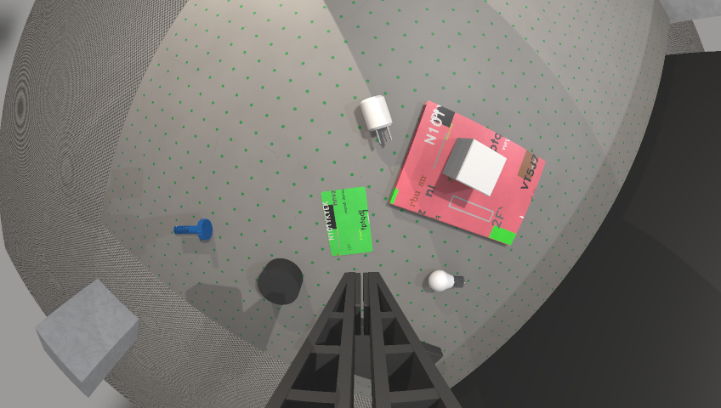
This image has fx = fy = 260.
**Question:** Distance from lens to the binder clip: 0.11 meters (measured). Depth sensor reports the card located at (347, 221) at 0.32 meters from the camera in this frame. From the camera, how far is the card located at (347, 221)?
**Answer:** 0.32 meters

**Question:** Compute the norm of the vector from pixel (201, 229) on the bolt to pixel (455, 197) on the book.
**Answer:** Roughly 0.32 meters

